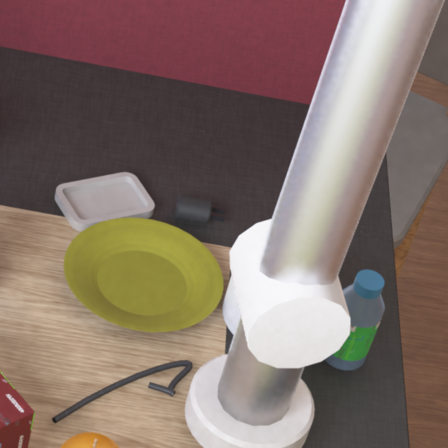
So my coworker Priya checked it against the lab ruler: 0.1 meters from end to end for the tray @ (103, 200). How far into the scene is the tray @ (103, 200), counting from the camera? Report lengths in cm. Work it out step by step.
Real size ~ 10.0 cm, as given
Endpoints: (61, 209), (147, 193)
Size in pixels = sqrt((147 - 61)**2 + (209 - 193)**2) = 87 px
Focal length ~ 1630 px
Depth = focal length * real size / size in pixels = 1630 * 10.0 / 87 = 187.4 cm
